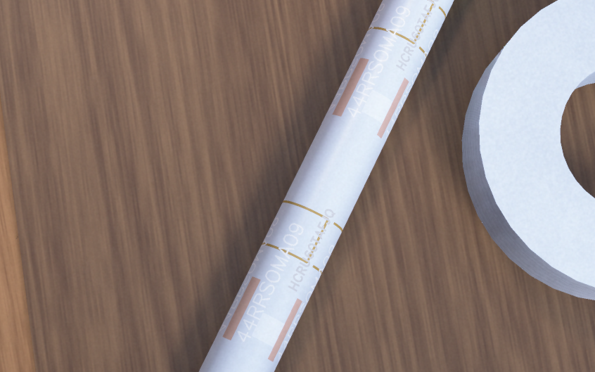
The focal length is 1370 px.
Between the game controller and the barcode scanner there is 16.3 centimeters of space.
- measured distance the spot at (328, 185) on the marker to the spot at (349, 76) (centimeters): 2.5
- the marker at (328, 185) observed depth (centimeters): 28.4
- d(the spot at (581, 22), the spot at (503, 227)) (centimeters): 4.6
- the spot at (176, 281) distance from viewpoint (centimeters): 29.3
